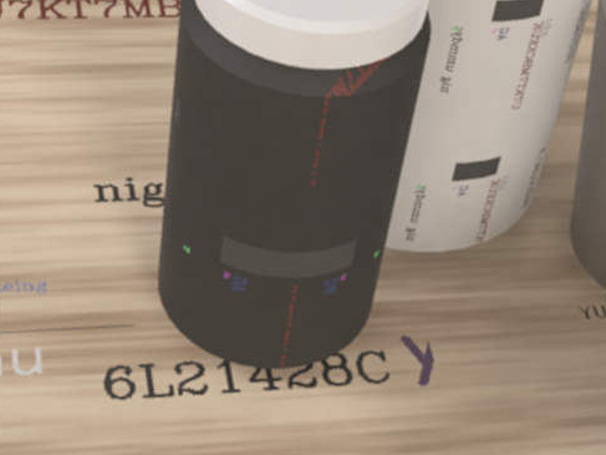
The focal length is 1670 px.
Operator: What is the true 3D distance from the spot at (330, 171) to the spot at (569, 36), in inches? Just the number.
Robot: 3.9
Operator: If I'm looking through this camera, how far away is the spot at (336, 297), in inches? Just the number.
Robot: 18.9
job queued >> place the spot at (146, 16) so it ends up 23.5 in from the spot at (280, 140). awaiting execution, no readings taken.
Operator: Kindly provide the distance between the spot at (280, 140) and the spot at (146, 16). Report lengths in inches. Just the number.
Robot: 7.8
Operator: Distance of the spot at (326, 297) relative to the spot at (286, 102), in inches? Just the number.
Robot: 3
